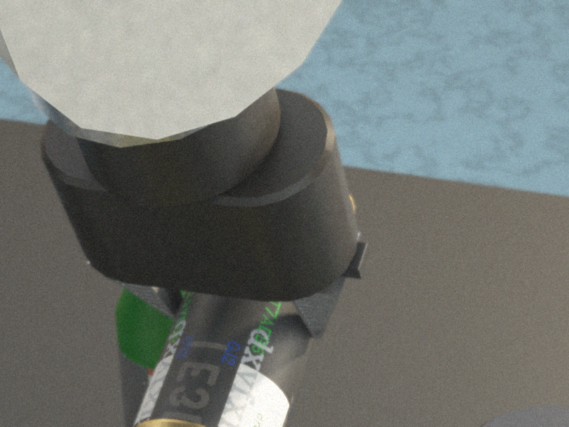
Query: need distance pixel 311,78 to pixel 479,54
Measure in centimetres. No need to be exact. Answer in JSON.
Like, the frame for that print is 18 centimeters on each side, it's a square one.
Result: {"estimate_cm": 29}
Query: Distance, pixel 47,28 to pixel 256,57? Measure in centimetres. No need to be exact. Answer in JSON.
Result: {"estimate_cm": 7}
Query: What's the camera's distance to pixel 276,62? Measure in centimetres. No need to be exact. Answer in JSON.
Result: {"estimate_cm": 48}
